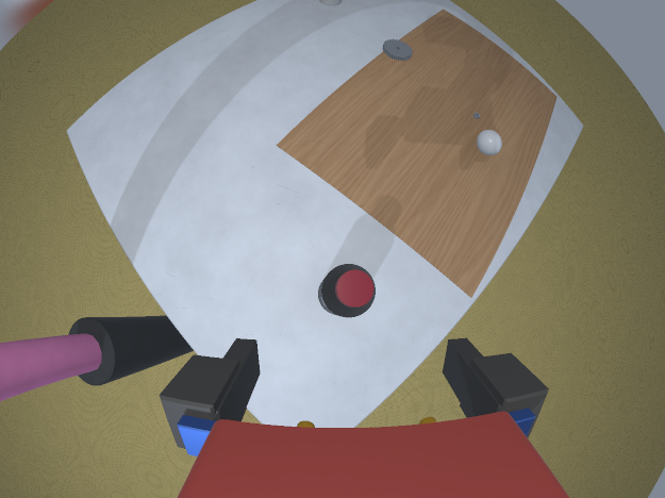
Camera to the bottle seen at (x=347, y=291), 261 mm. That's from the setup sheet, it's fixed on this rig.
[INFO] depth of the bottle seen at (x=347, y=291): 261 mm
